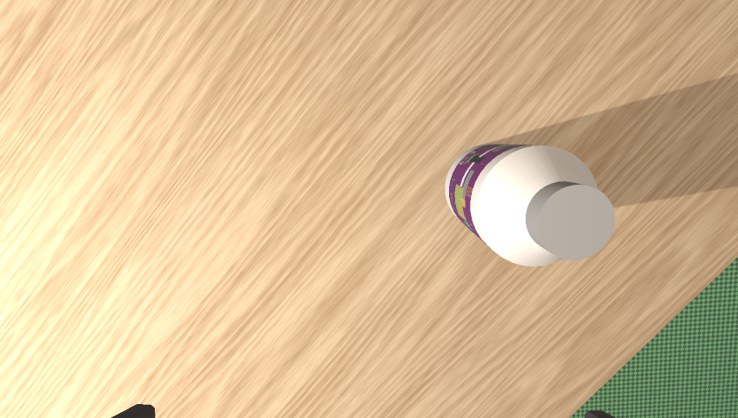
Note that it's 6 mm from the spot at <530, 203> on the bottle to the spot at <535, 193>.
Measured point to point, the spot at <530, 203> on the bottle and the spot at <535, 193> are 6 mm apart.
